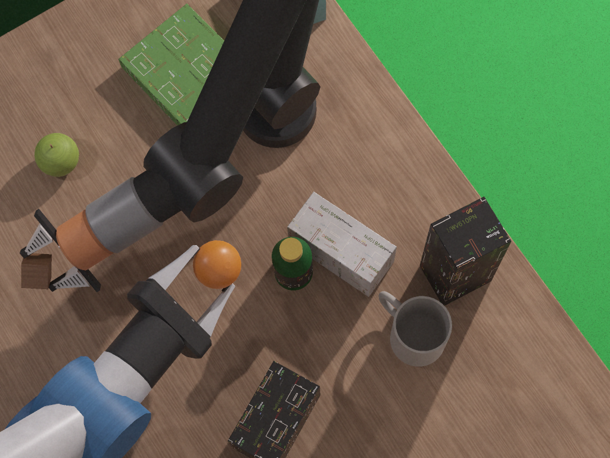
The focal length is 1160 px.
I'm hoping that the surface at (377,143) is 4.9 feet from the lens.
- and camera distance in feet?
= 5.5
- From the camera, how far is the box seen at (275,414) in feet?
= 4.9
